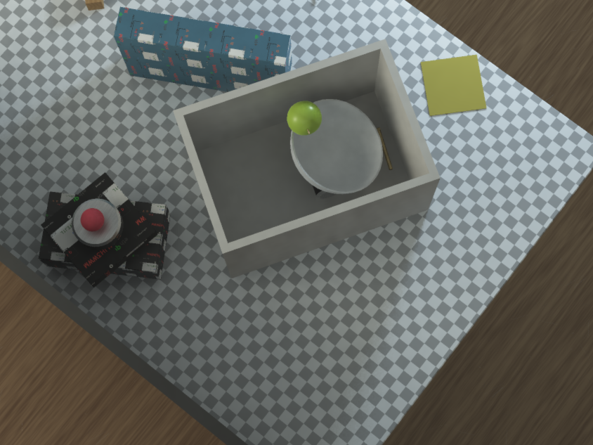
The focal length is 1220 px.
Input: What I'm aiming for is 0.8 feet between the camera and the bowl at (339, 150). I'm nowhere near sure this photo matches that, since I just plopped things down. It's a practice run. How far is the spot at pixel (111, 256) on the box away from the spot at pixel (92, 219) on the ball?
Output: Approx. 0.3 feet.
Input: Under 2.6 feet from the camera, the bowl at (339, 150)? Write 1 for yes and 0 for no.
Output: 0
